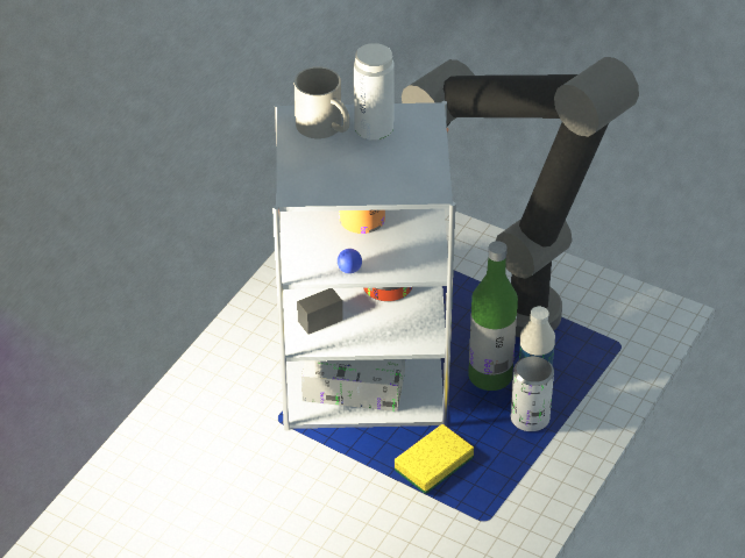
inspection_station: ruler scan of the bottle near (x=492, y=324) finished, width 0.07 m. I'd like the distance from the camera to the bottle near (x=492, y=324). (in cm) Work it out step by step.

True span ~ 7.0 cm (your figure)
Edges: (472, 314), (516, 316)
Span in the image = sqrt((516 - 472)**2 + (316 - 314)**2) = 44 px
Focal length ~ 2000 px
Distance from the camera = focal length * true span / span in the image = 2000 * 7.0 / 44 = 318.2 cm
